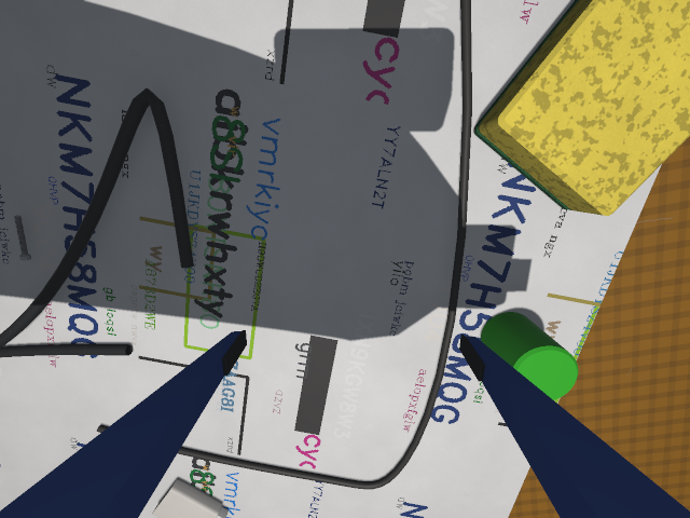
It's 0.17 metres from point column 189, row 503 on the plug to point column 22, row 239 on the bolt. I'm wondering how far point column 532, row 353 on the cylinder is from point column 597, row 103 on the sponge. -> It comes to 0.092 metres.
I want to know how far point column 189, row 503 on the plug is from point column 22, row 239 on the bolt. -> It's 0.17 metres, as stated.
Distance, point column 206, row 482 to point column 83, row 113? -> I get 0.21 metres.
